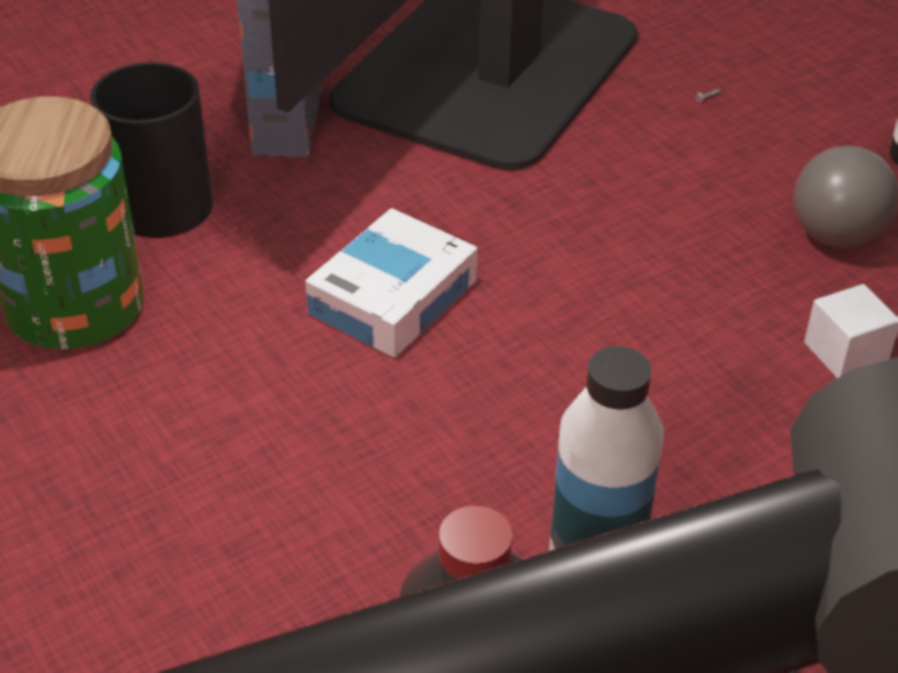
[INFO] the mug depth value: 939 millimetres.
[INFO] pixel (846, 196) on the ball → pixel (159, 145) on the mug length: 434 millimetres.
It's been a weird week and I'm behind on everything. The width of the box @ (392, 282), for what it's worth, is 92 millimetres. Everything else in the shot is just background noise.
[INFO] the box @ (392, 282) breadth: 92 millimetres.
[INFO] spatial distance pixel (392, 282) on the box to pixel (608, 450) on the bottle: 246 millimetres.
